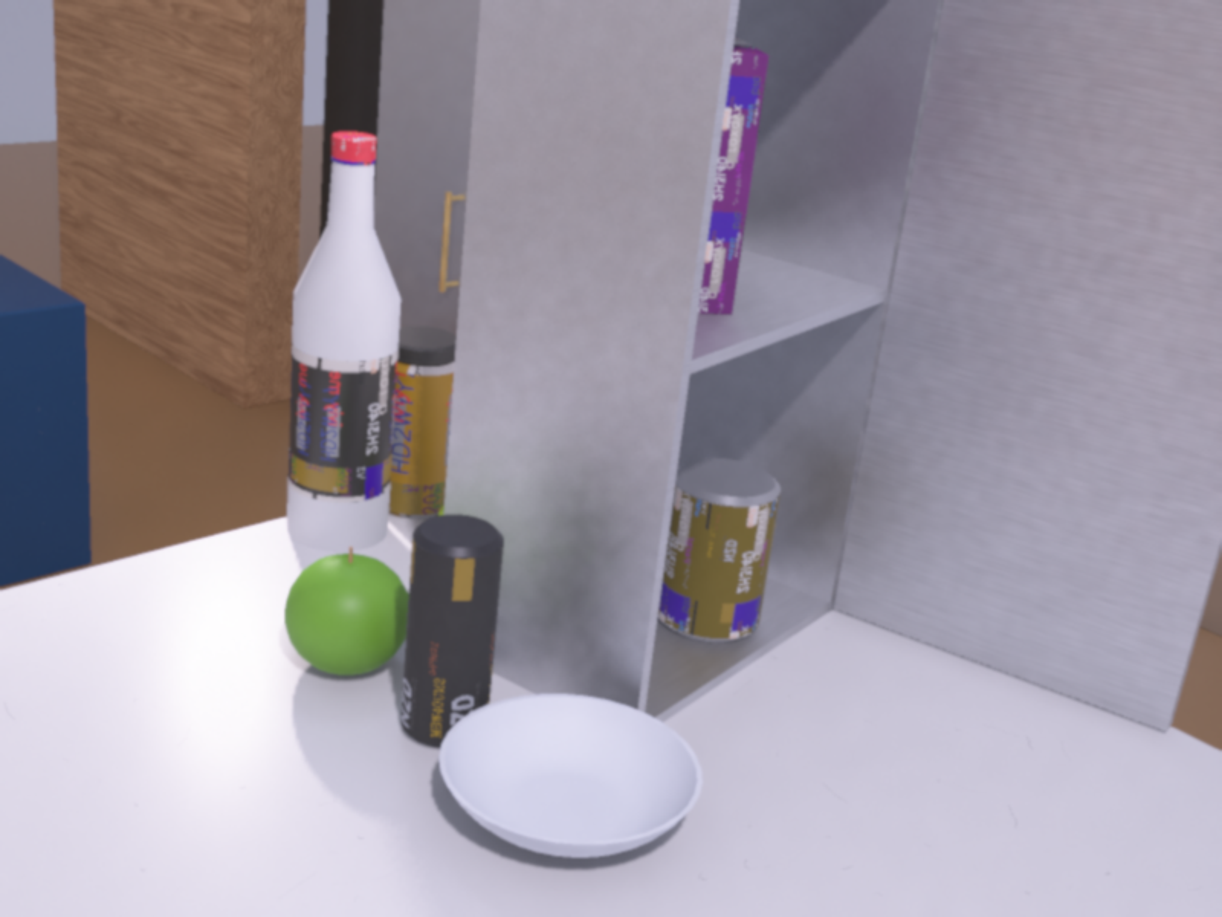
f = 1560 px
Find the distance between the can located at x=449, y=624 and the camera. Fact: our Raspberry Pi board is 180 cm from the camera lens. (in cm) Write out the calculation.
True span: about 14.0 cm
Edge pixels: (439, 748), (460, 515)
Span in pixels = sqrt((460 - 439)^2 + (748 - 515)^2) = 234 px
Distance from the camera = focal length * true span / span in pixels = 1560 * 14.0 / 234 = 93.3 cm
